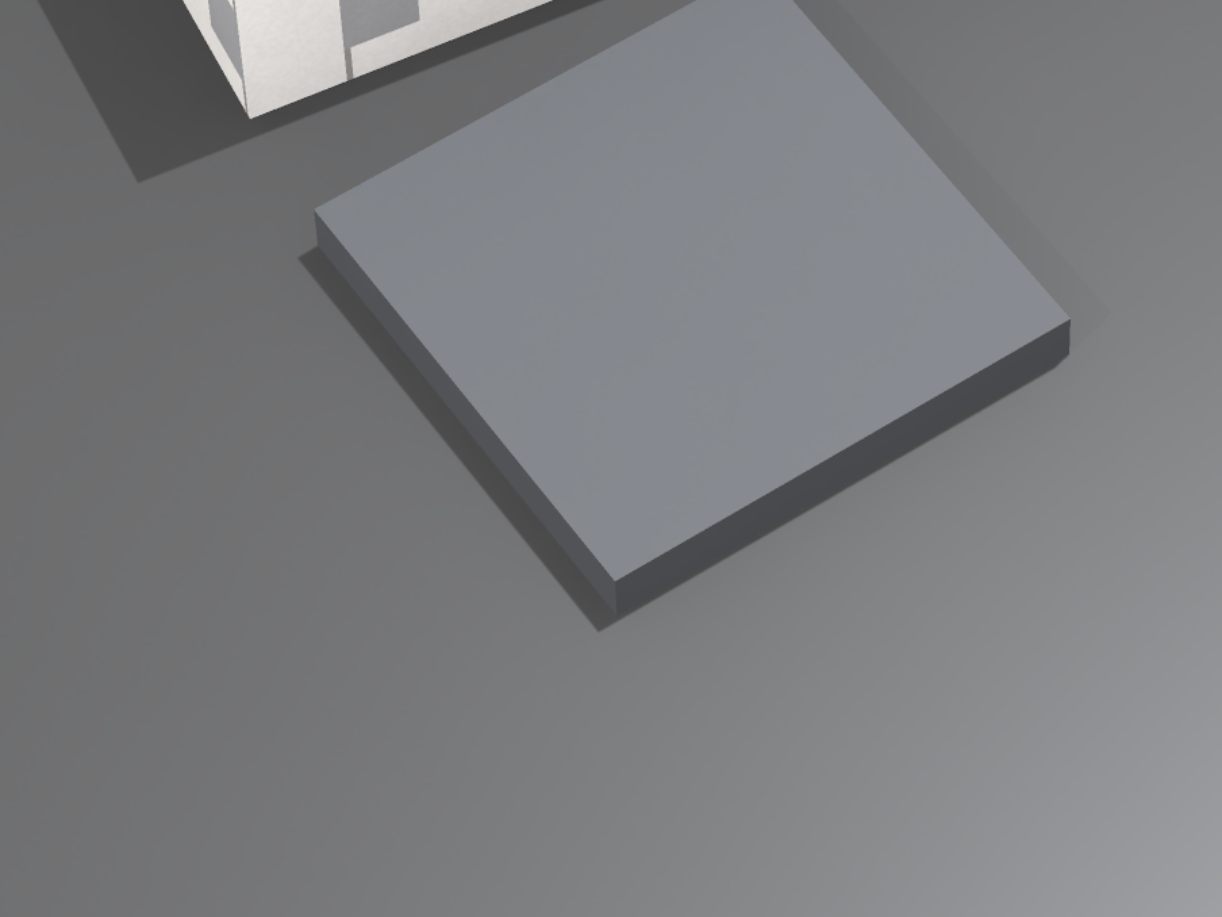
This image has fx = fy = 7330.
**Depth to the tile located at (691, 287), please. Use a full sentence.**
The camera sees the tile located at (691, 287) at a depth of 87.2 cm.

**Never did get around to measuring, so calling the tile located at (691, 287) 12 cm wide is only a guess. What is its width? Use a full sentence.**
Measured across, the tile located at (691, 287) comes to 6.6 cm.

